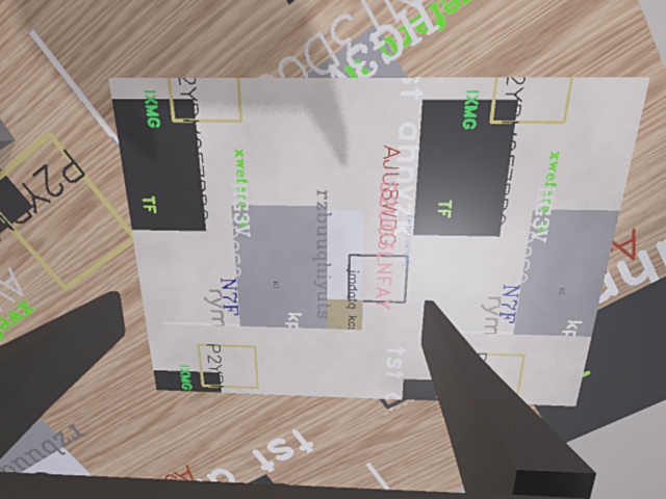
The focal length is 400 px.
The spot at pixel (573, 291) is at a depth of 25 centimetres.
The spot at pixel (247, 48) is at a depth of 21.8 centimetres.
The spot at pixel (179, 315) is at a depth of 26.9 centimetres.
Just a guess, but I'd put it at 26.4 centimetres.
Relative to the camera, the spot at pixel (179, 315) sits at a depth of 26.9 centimetres.
